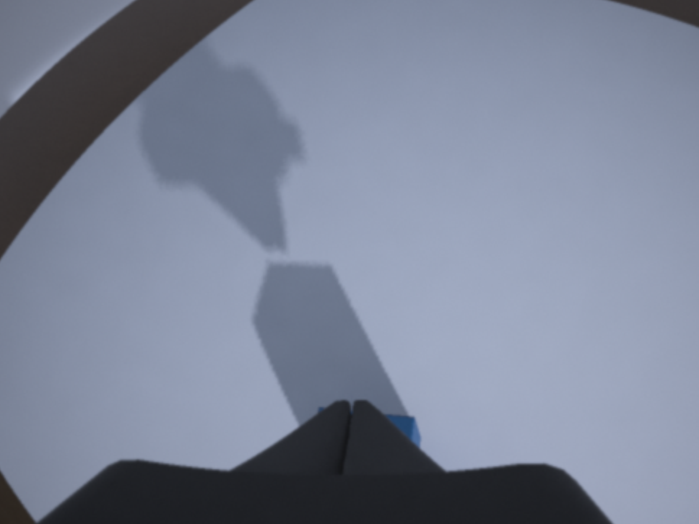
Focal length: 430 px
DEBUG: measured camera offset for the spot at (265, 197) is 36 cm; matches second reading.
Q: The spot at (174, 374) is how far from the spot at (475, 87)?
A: 37.6 cm
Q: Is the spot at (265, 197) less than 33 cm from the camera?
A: no
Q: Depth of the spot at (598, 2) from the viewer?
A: It's 46.8 cm away.
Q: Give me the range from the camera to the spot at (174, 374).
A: The camera is 28.5 cm from the spot at (174, 374).
